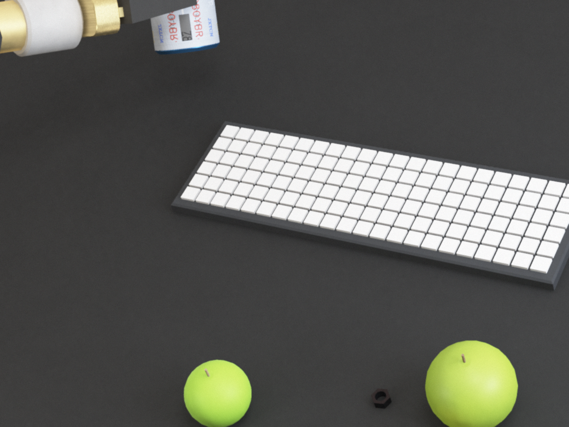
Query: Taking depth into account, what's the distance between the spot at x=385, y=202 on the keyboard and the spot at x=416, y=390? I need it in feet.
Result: About 0.7 feet
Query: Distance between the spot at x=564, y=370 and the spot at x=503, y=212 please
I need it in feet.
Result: About 0.6 feet
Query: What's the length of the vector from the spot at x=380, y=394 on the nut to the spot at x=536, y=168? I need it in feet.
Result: About 1 foot
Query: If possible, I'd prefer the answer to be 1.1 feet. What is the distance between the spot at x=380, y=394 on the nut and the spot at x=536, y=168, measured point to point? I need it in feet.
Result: About 1 foot
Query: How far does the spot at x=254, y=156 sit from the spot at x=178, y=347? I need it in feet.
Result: About 0.8 feet
